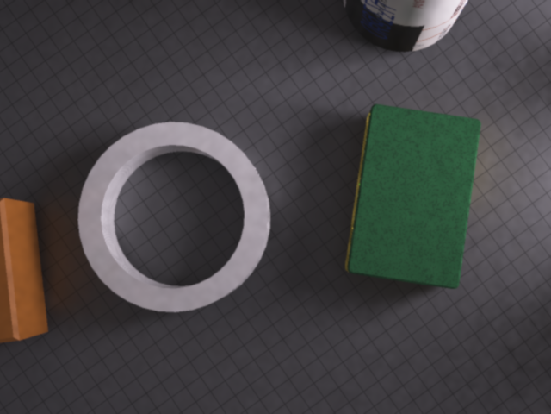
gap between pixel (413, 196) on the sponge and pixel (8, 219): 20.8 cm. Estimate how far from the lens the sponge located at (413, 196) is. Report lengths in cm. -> 36.7 cm
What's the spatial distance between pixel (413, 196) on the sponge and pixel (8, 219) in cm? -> 20.8 cm
